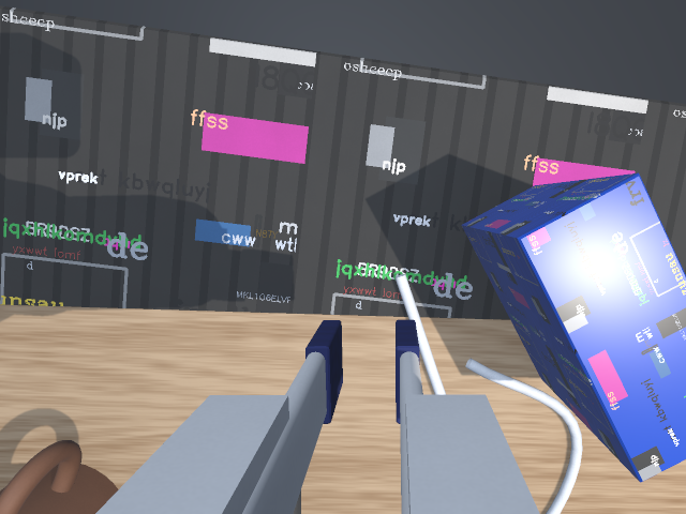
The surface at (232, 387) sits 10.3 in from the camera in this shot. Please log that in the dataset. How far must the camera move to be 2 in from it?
8.3 in
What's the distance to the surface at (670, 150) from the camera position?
9 in
